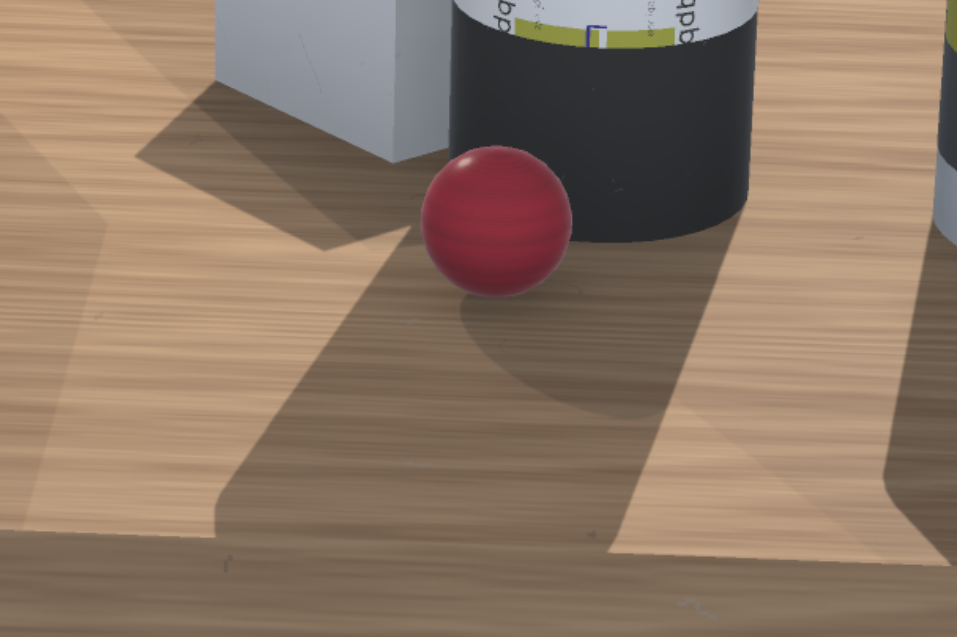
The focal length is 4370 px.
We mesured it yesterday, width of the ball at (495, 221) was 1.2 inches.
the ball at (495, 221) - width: 1.2 inches.
